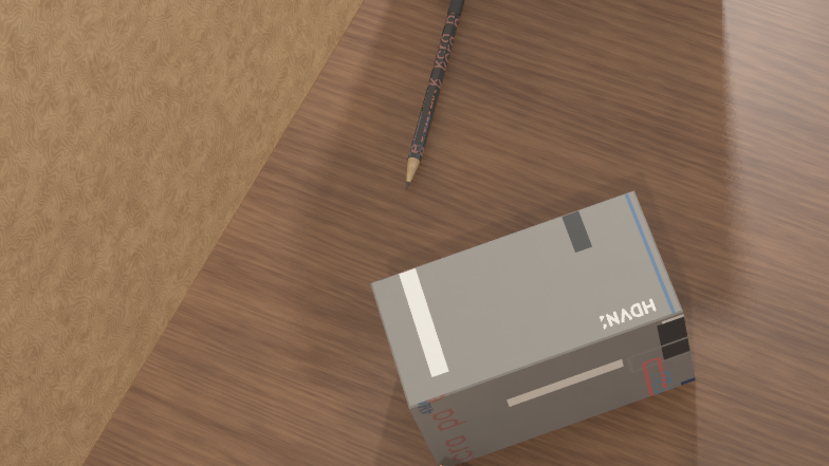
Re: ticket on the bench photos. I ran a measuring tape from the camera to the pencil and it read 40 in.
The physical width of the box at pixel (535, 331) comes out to 5 in.
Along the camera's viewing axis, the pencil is 40 in out.
